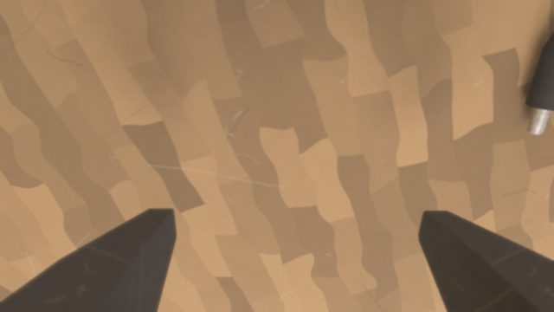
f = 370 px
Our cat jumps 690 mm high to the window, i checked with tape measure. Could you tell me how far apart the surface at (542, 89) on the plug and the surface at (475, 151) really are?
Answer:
33 mm
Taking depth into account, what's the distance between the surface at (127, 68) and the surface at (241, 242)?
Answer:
90 mm
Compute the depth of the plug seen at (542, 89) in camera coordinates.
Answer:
134 mm
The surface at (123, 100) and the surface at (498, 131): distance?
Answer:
151 mm
